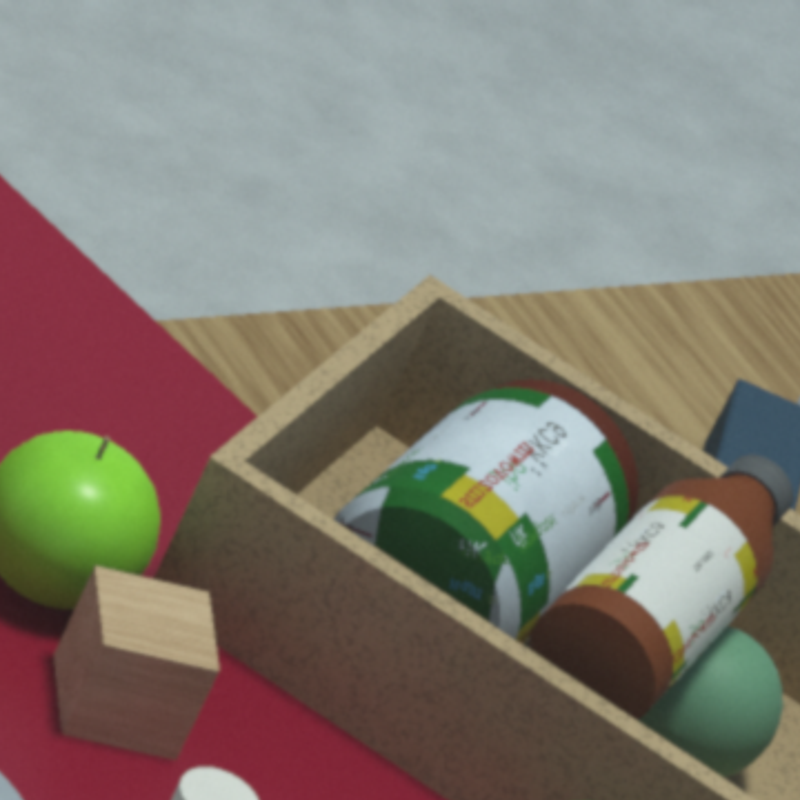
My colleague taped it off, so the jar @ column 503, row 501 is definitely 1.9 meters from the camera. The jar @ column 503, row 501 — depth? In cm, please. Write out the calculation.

Distance = 190.0 cm (from the question)
There's nothing to calculate: the depth is 190.0 cm.
